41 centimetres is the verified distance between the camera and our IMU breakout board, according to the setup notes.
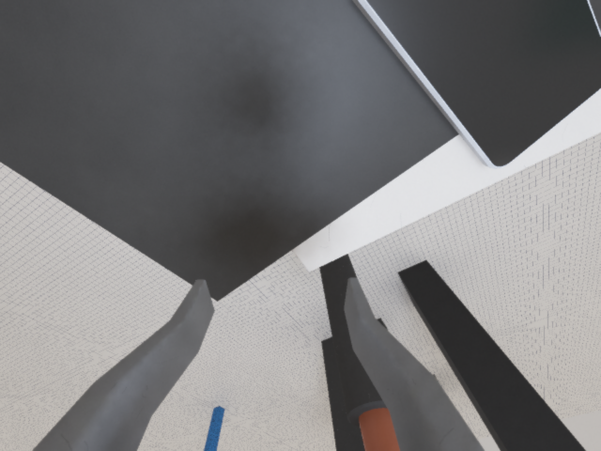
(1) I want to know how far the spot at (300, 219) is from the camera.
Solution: about 17.6 centimetres
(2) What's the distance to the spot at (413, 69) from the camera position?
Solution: about 12.3 centimetres
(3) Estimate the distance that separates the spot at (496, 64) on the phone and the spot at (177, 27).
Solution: about 17.2 centimetres
